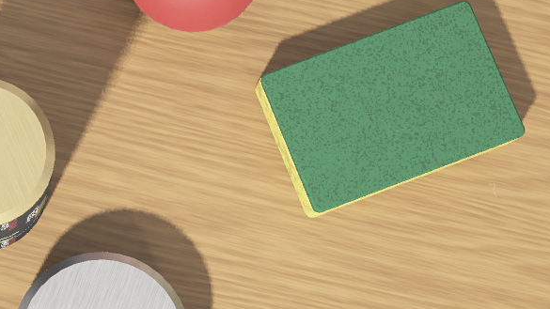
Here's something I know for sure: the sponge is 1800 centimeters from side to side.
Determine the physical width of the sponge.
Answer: I think there's been a mix-up: it looks like 7.3 centimeters, not 1800 centimeters.
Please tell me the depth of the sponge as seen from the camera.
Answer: ~90.1 centimeters.
